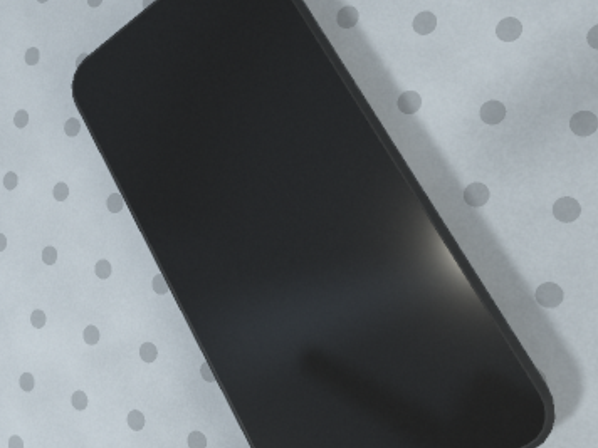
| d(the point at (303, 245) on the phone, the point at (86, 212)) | 7.3 cm |
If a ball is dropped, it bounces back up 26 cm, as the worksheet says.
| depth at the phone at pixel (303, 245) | 17.5 cm |
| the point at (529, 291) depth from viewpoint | 16.6 cm |
